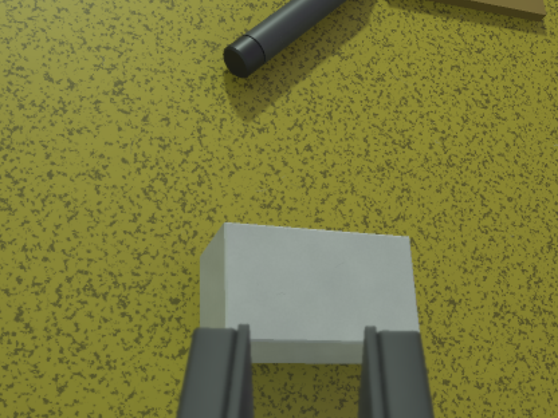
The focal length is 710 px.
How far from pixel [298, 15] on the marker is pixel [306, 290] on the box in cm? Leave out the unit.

15

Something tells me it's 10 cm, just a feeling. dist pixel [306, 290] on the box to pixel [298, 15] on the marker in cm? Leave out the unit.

15

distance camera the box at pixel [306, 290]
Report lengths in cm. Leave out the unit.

25

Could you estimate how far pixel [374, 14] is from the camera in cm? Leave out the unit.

37

